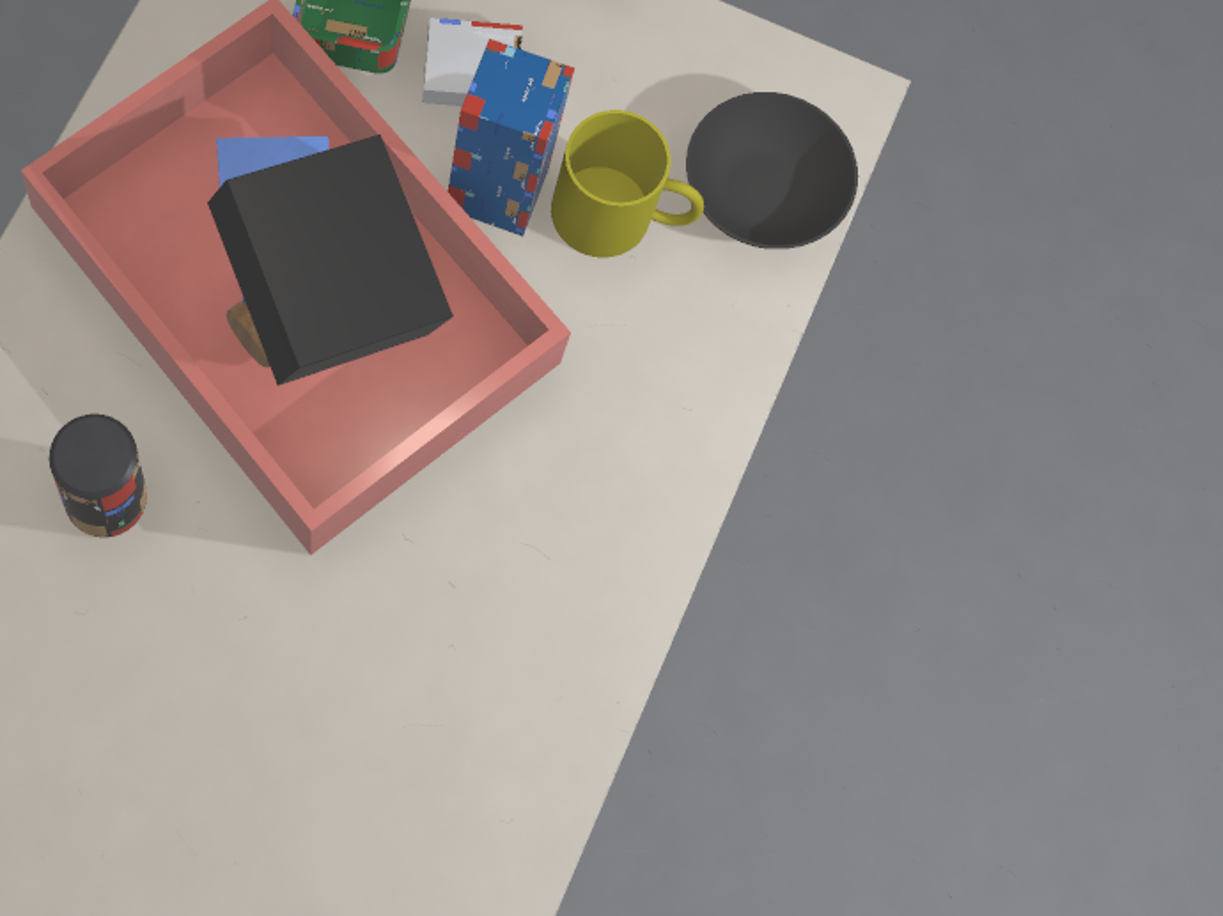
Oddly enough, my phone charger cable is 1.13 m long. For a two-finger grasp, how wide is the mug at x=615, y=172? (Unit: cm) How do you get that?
Distance from the camera ≈ 180.8 cm
Edges: (552, 209), (668, 157)
Apparent span = sqrt((668 - 552)^2 + (209 - 157)^2) = 127 px
Focal length ≈ 2220 px
Physical span = distance from the camera * apparent span / focal length = 180.8 * 127 / 2220 = 10.3 cm
